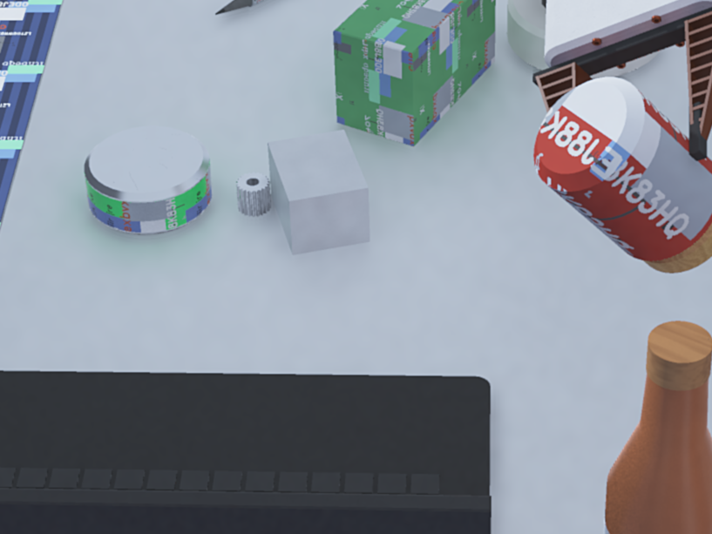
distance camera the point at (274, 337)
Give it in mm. about 1382 mm
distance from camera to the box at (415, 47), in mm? about 1495 mm
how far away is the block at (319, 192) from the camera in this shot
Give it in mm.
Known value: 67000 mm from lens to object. Roughly 1426 mm. The 67000 mm figure must have the wrong number or unit.
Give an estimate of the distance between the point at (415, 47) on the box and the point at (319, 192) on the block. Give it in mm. about 138 mm
